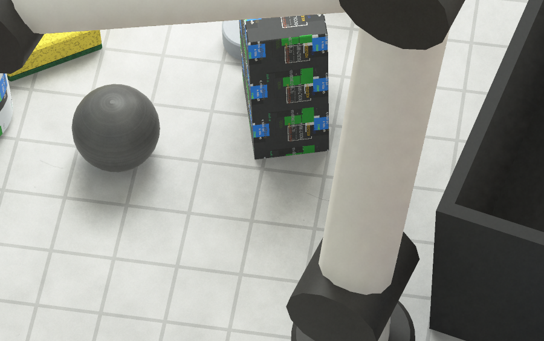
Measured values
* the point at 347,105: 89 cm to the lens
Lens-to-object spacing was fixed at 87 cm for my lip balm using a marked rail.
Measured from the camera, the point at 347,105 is 89 cm away.
